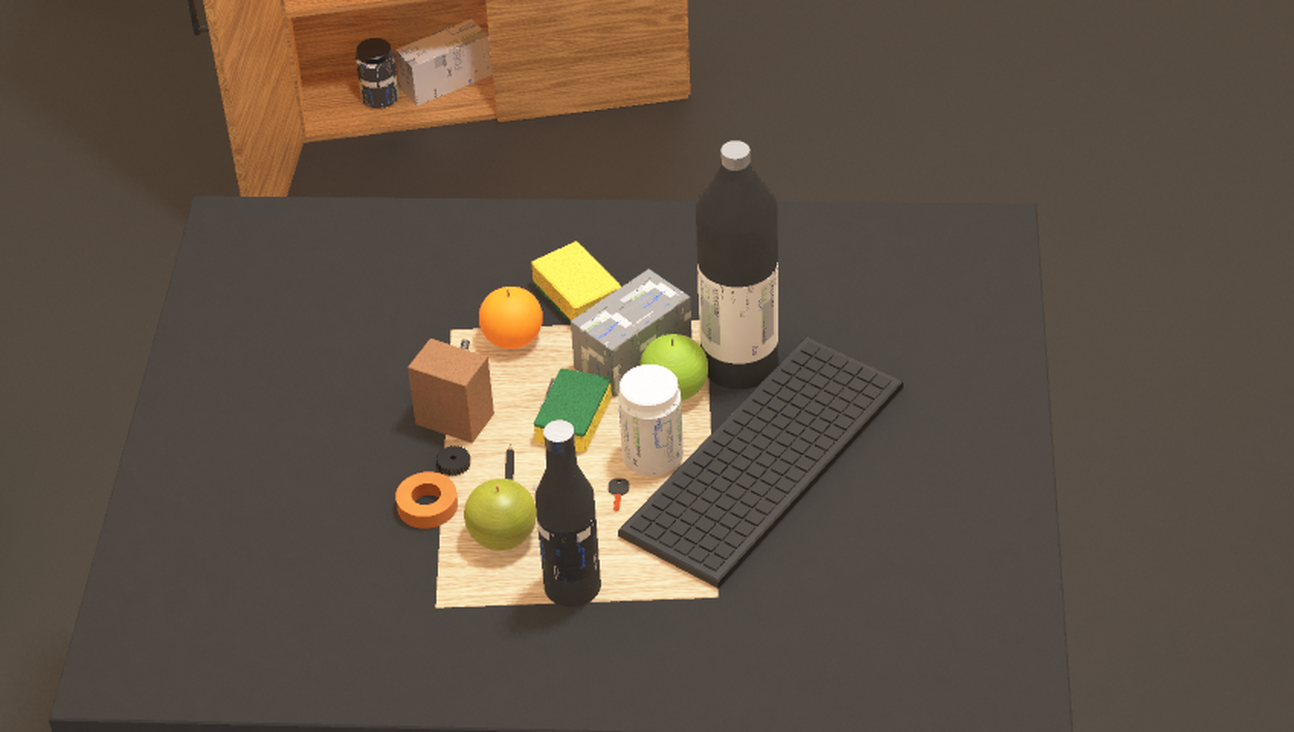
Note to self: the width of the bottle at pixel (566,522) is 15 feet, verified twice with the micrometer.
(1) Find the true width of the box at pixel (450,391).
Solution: roughly 0.3 feet
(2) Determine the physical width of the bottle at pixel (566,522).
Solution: Roughly 0.2 feet. The 15 feet figure must have the wrong number or unit.
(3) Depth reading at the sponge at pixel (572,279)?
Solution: Close to 10.1 feet.
